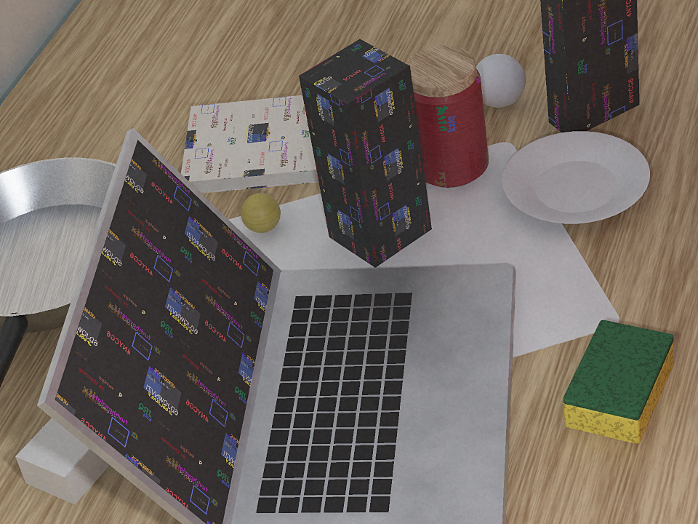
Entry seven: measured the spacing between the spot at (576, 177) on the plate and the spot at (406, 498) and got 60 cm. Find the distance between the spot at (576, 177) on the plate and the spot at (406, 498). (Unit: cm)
60 cm
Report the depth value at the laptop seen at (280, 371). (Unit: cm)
203 cm
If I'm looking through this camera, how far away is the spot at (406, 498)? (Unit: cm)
185 cm
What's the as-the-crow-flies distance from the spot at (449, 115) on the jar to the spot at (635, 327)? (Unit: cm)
41 cm
